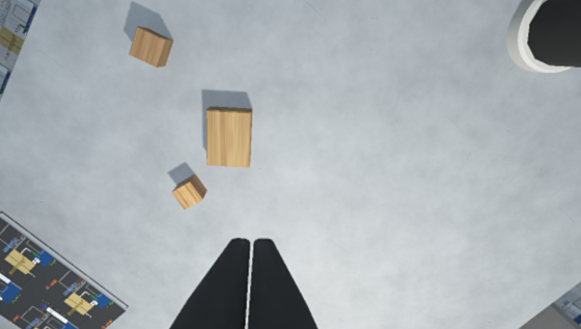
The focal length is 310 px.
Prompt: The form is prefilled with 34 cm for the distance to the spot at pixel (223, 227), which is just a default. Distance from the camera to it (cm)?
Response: 42.2

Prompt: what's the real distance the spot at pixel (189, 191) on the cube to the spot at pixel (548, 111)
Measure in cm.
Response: 44.2

